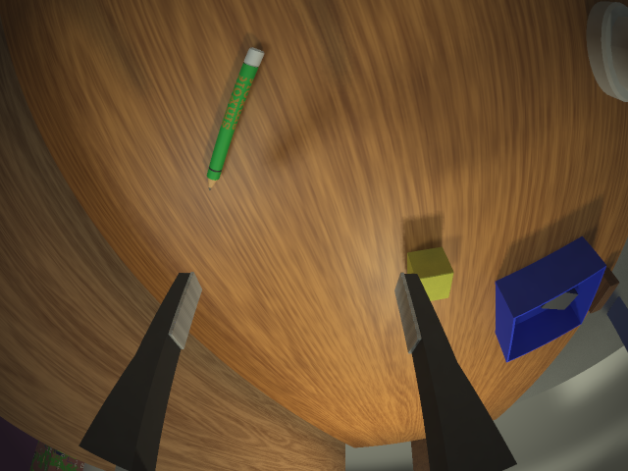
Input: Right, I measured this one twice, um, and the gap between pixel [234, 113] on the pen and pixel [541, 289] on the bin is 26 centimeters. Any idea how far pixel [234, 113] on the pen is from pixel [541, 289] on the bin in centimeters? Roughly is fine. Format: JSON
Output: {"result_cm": 26}
